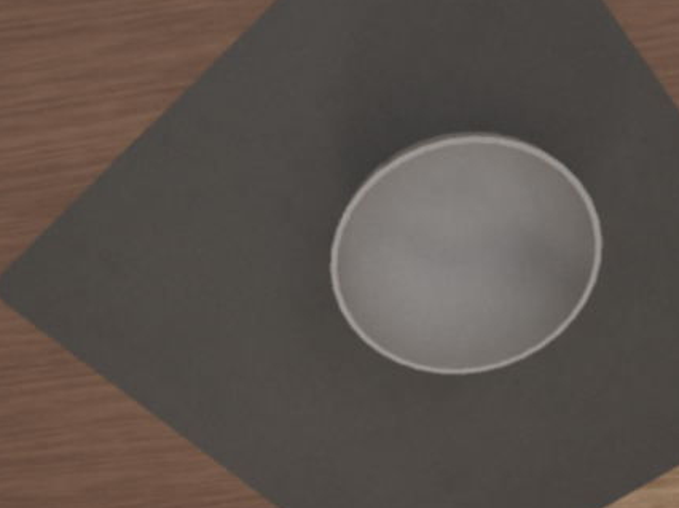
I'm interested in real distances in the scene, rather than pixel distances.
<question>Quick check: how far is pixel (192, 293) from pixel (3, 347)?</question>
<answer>12.8 cm</answer>
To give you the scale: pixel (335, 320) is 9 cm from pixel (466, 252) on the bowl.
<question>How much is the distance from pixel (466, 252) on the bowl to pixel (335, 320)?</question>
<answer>9 cm</answer>
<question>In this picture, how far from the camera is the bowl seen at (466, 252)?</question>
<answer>45.3 cm</answer>
